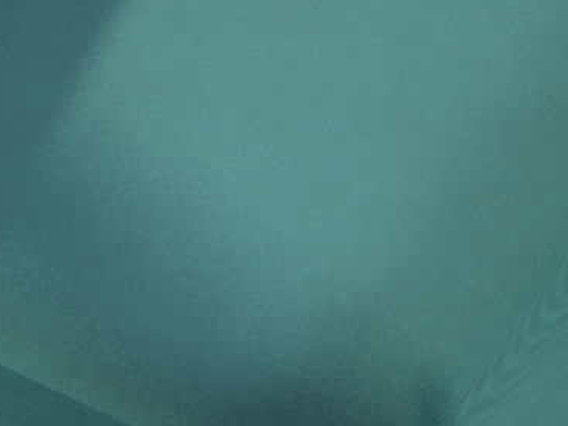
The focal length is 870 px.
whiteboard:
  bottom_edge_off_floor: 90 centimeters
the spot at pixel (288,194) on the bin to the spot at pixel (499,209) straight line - 6 centimeters
